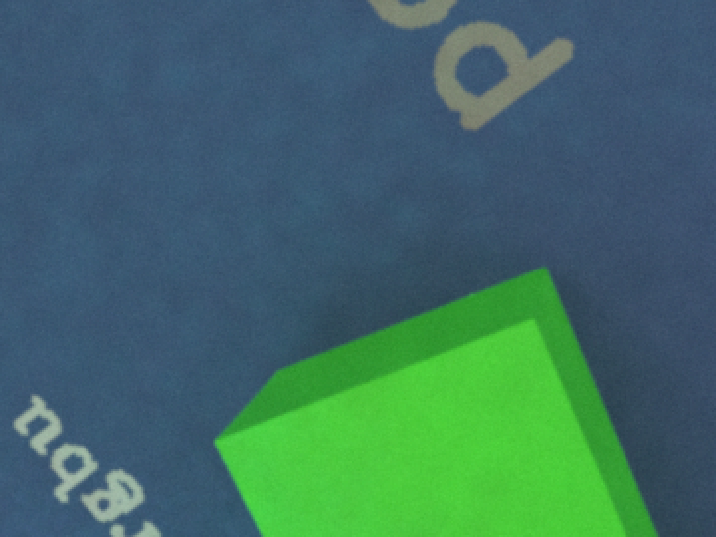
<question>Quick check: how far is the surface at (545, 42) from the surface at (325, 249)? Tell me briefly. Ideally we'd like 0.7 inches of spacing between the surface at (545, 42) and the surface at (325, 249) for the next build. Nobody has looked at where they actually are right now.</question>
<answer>Looks like 1.3 inches.</answer>
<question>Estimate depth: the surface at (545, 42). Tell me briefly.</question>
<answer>Roughly 4.8 inches from the viewpoint.</answer>
